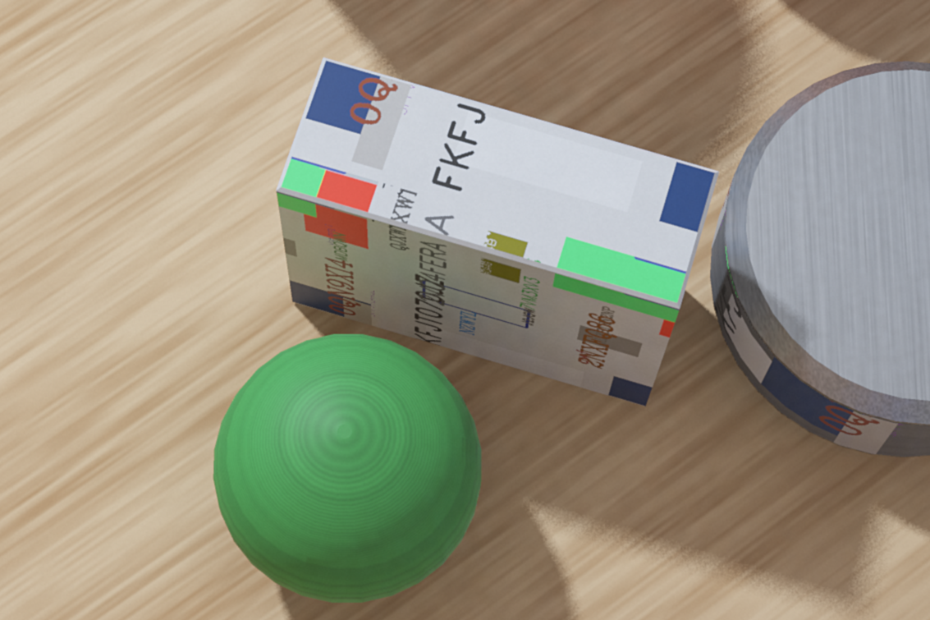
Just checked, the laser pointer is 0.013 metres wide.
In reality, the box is 0.084 metres wide.
